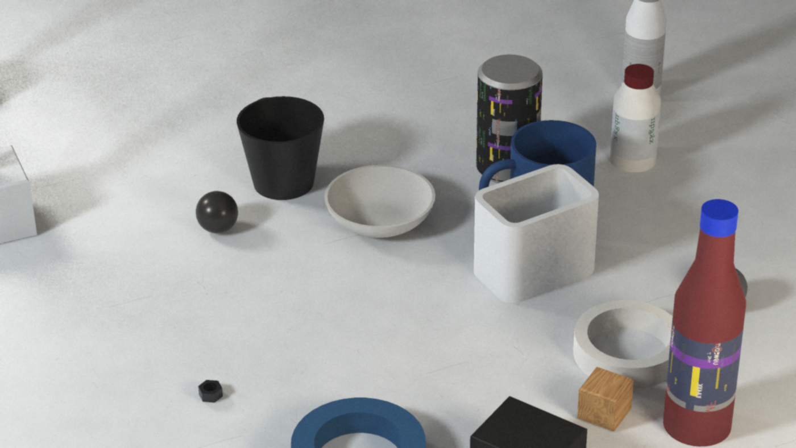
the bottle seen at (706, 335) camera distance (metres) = 1.62
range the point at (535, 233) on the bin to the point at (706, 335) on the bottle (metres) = 0.25
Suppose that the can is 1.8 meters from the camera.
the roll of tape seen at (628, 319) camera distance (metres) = 1.67
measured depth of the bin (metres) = 1.67
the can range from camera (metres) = 1.8
